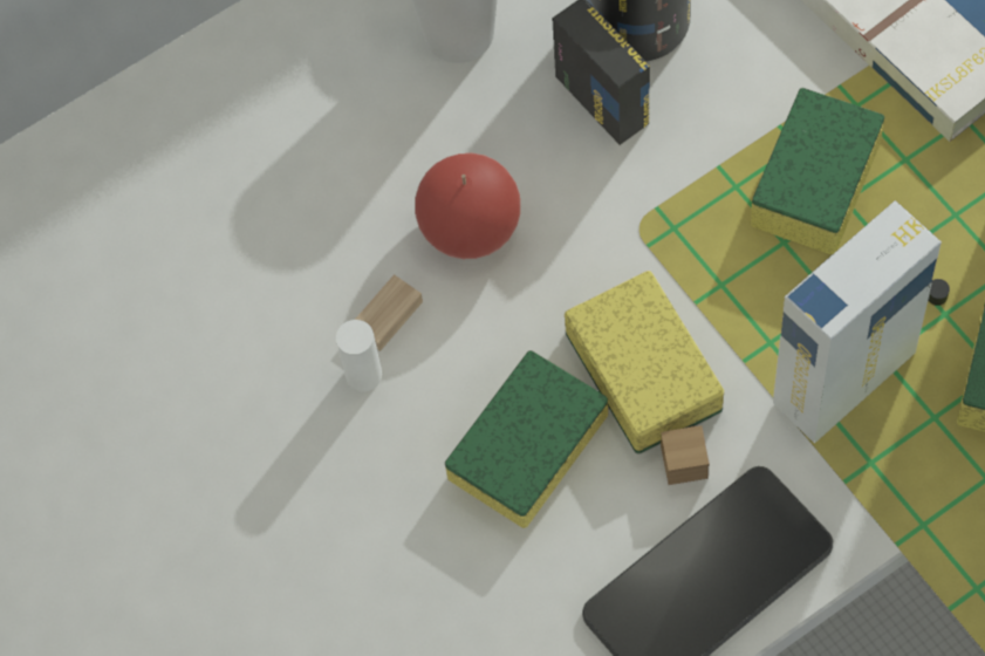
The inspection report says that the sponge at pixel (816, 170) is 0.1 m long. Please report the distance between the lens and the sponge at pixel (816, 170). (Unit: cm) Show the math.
Physical size ≈ 10.0 cm (from the question)
Endpoints: (788, 239), (844, 102)
Size in pixels = sqrt((844 - 788)^2 + (239 - 102)^2) = 148 px
Focal length ≈ 2580 px
Distance from the camera = focal length * physical size / size in pixels = 2580 * 10.0 / 148 = 174.3 cm
